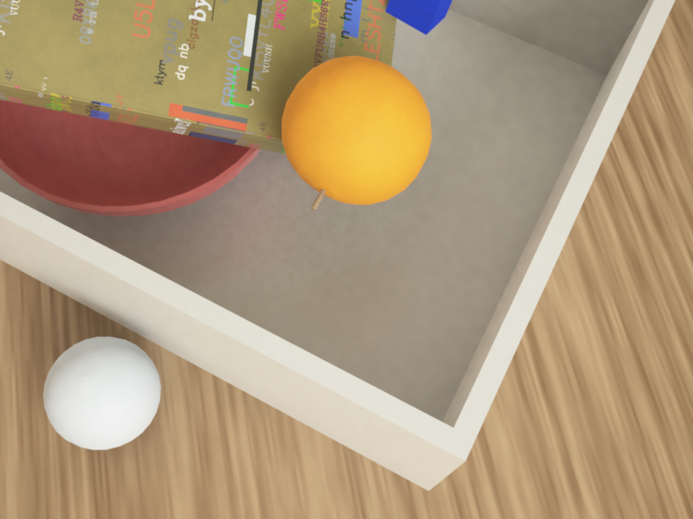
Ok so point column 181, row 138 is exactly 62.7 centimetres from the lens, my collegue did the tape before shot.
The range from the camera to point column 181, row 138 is 62.7 centimetres.
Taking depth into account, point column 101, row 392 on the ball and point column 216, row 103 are 20.2 centimetres apart.
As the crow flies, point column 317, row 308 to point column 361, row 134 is 18.9 centimetres.
